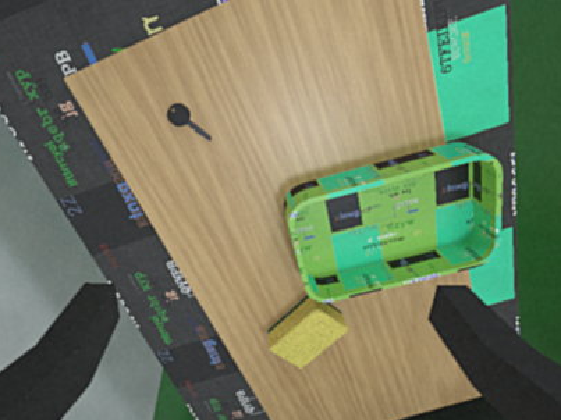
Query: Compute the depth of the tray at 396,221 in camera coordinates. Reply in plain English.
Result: Roughly 45.1 cm.
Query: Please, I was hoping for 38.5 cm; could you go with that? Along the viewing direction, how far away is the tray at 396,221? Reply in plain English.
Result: Somewhere near 45.1 cm.
